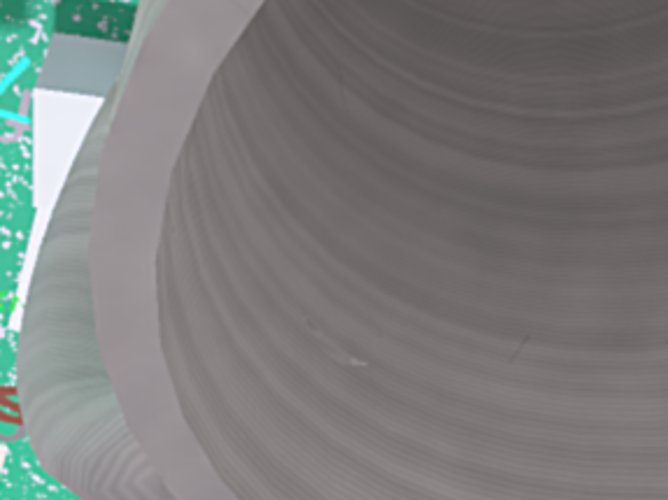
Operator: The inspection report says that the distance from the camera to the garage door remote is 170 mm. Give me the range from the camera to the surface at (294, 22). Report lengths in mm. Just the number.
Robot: 108
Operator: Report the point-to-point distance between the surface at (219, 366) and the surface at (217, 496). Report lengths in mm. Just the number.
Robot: 7
